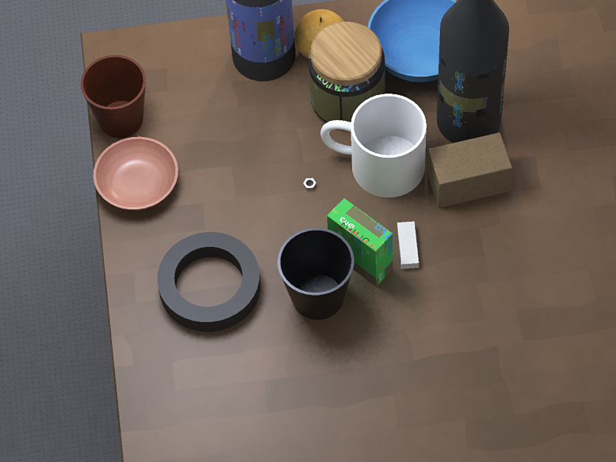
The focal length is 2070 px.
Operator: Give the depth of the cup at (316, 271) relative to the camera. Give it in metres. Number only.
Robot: 2.32
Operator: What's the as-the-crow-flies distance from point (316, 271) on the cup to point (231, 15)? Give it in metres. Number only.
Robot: 0.31
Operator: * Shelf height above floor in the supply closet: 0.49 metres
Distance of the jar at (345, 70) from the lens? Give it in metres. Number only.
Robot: 2.34
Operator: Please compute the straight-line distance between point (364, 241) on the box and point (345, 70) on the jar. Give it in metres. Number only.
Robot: 0.21
